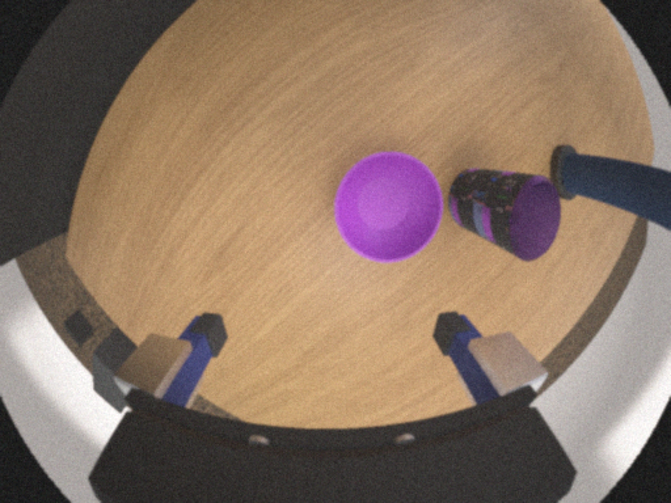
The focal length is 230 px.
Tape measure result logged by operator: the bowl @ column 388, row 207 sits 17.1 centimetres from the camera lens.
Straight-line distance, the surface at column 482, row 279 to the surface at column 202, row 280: 28.3 centimetres.
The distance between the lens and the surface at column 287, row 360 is 22.8 centimetres.
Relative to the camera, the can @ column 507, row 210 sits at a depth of 10.1 centimetres.
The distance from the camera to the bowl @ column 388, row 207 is 17.1 centimetres.
